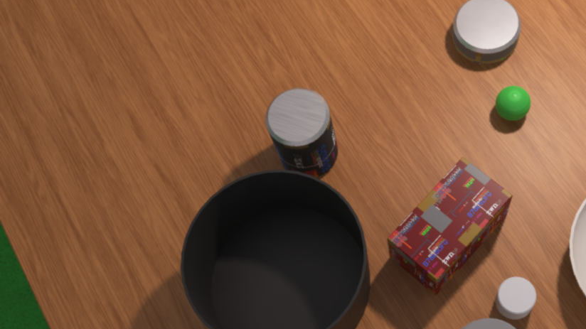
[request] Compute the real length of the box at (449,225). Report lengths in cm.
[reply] 14.2 centimeters
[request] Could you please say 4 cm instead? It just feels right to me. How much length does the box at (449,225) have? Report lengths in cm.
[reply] 14.2 centimeters
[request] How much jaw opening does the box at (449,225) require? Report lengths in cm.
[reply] 8.6 centimeters
